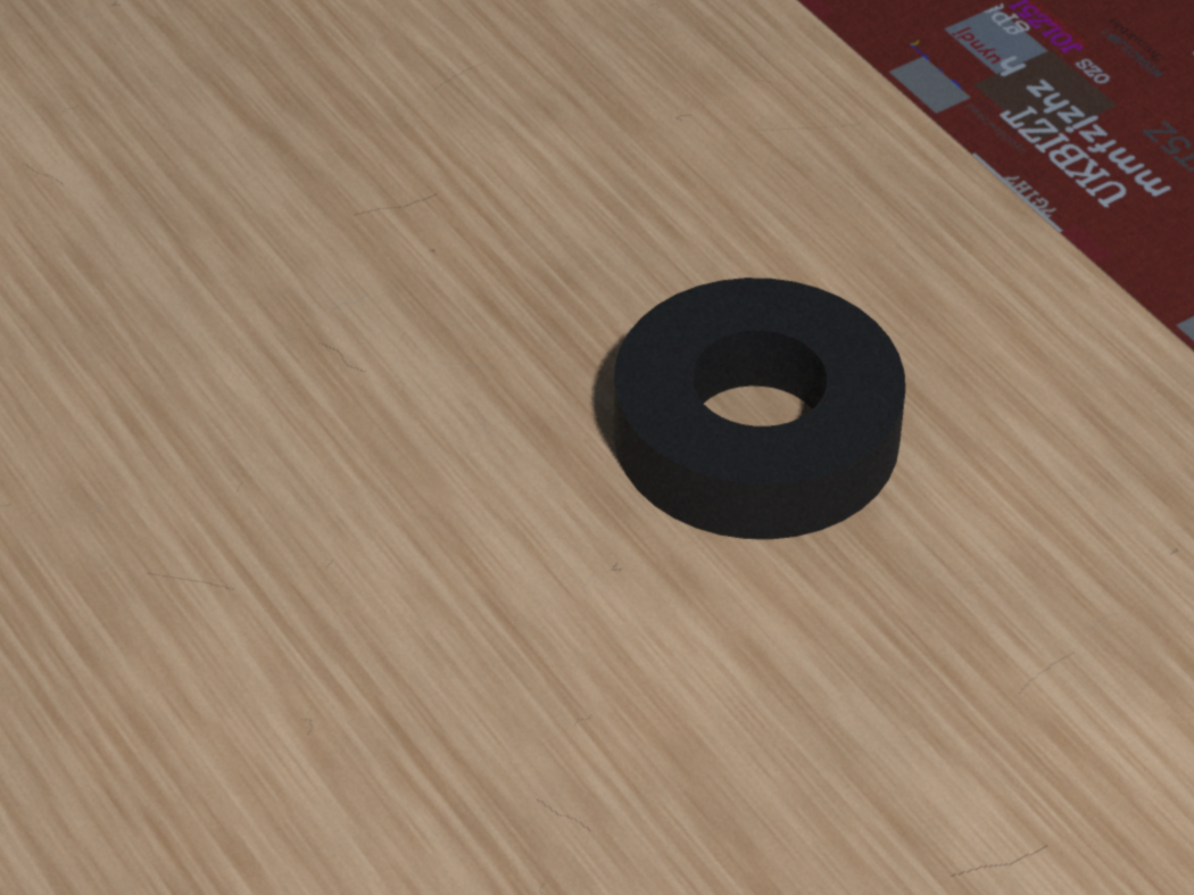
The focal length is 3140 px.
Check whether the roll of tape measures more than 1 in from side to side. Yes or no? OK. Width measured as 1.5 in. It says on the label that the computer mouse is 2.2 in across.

yes

